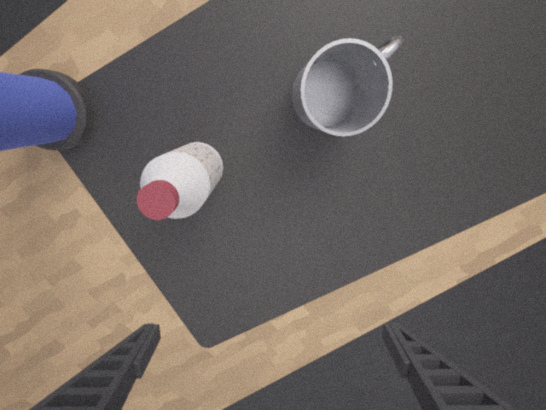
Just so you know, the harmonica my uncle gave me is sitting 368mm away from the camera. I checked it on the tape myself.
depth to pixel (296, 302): 460mm
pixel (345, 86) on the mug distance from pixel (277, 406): 1372mm
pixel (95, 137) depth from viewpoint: 388mm
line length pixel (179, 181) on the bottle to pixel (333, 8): 262mm
